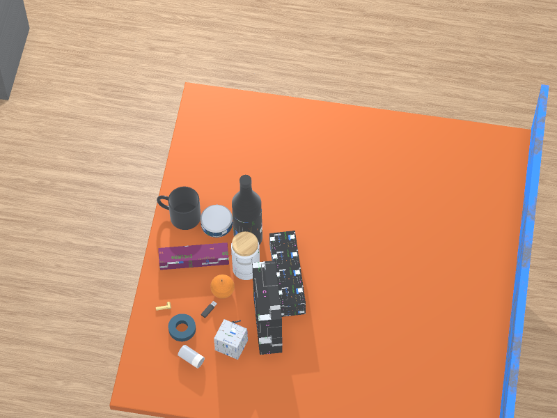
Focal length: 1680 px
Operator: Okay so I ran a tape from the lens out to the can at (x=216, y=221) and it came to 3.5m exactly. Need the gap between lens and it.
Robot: 3.5m
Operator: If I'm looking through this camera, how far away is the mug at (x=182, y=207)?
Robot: around 3.54m
